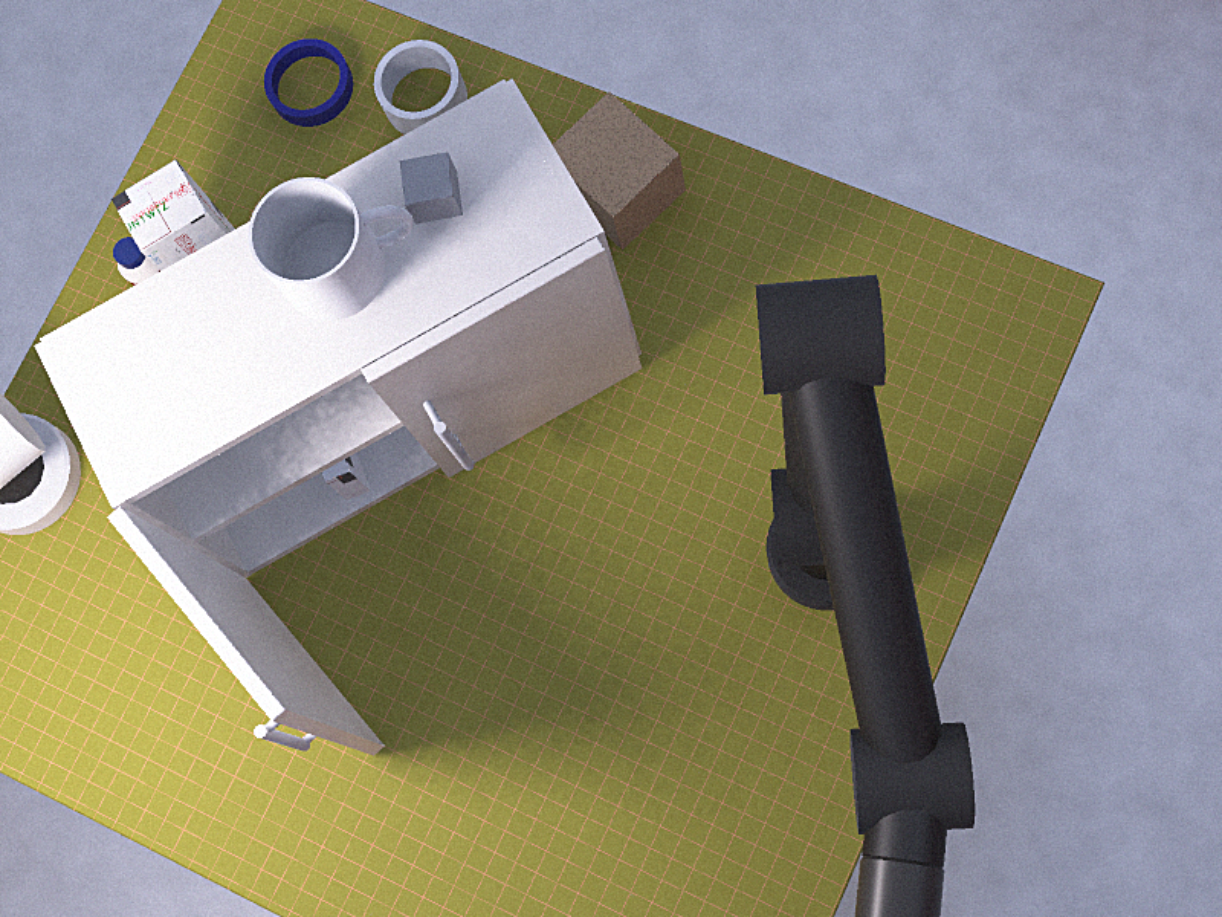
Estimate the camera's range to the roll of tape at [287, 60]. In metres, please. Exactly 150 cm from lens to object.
1.5 m.

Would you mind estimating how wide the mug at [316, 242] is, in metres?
0.09 m.

